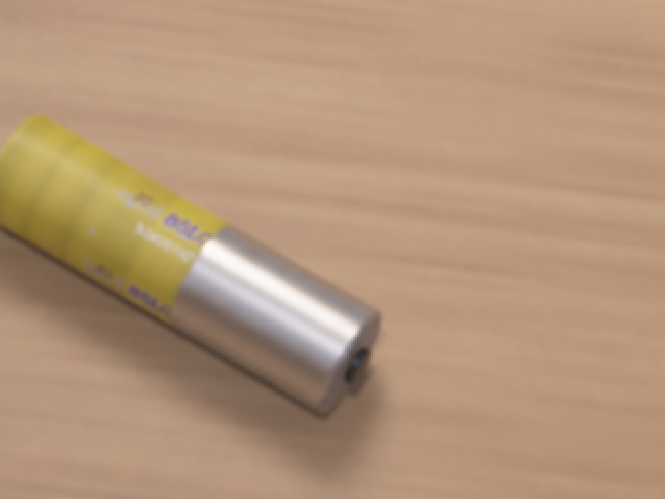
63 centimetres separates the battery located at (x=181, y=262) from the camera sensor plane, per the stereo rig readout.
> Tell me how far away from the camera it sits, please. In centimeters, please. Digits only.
63
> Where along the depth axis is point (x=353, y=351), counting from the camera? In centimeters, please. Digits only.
62.9
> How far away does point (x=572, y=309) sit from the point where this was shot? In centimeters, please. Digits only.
64.5
